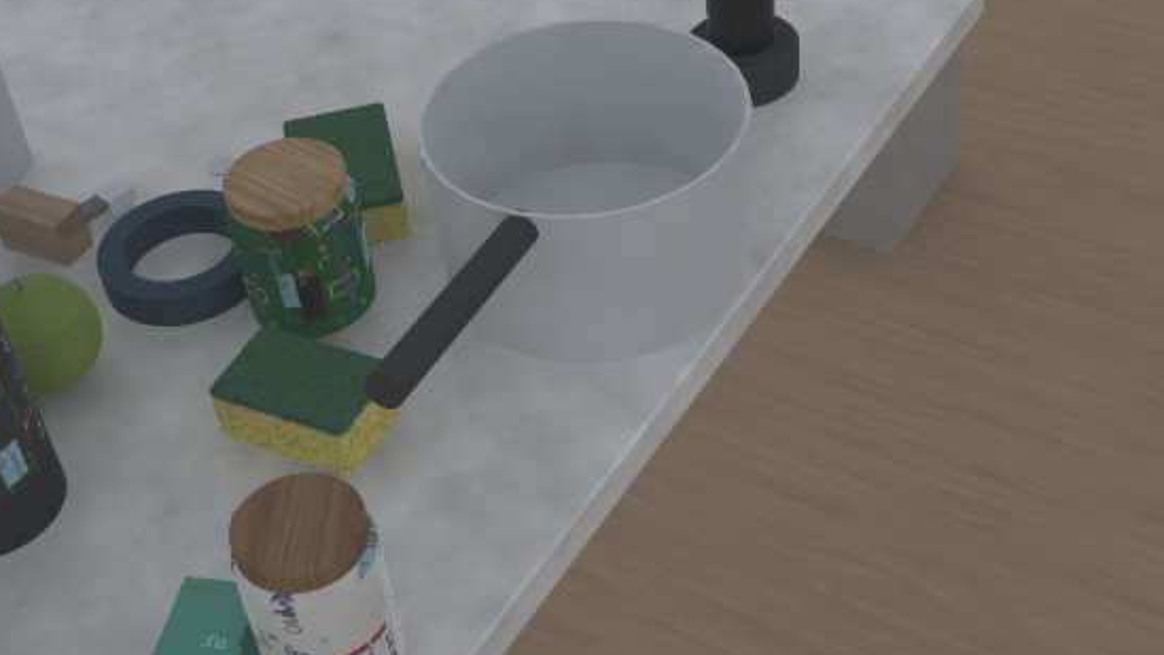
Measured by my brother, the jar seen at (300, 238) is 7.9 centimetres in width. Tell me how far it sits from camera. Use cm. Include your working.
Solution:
Real size = 7.9 cm (as stated)
Edge pixels: (235, 252), (363, 224)
Size in pixels = √((363 - 235)² + (252 - 224)²) = 131 px
Focal length ≈ 1760 px
Distance = focal length × real size / size in pixels = 1760 × 7.9 / 131 = 106.1 cm
